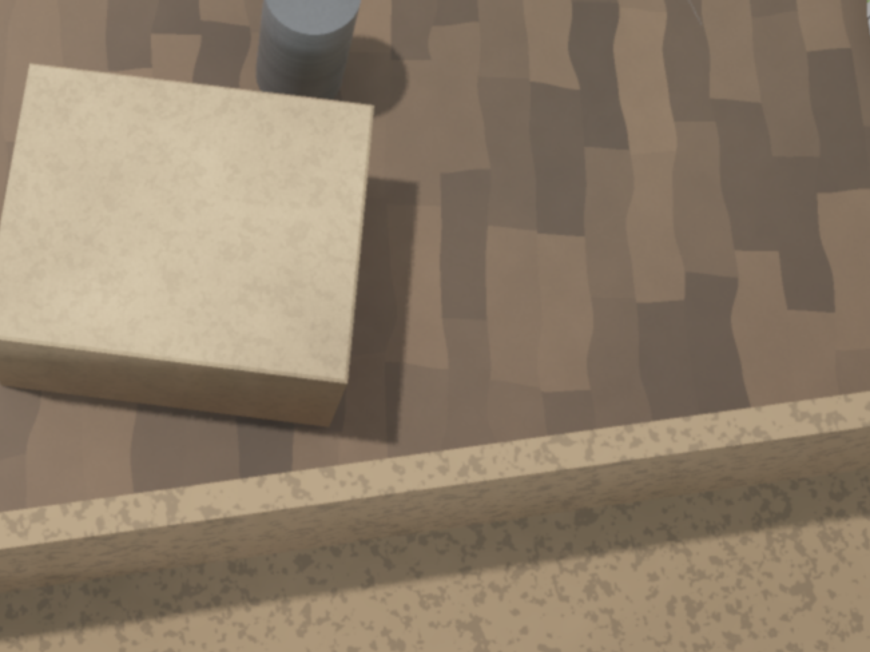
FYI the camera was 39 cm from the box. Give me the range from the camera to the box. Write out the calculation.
Depth ≈ 39.0 cm (as stated)
No estimate is needed, so the answer is 39.0 cm.
